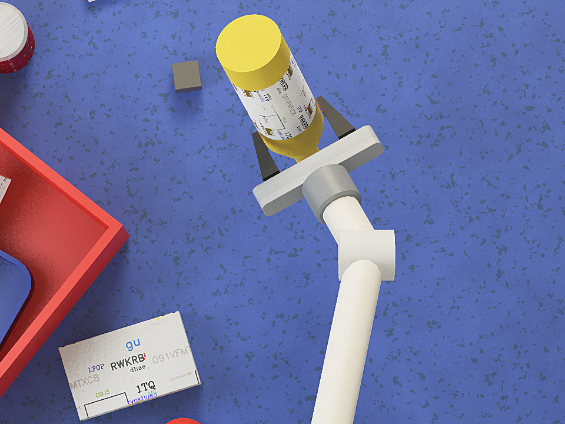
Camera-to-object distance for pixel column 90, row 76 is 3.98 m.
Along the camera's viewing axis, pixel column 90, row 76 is 3.98 m out.
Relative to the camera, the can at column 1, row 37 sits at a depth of 3.85 m.
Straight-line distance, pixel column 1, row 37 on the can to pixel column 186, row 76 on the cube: 0.29 m.
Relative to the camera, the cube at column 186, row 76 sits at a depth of 3.94 m.
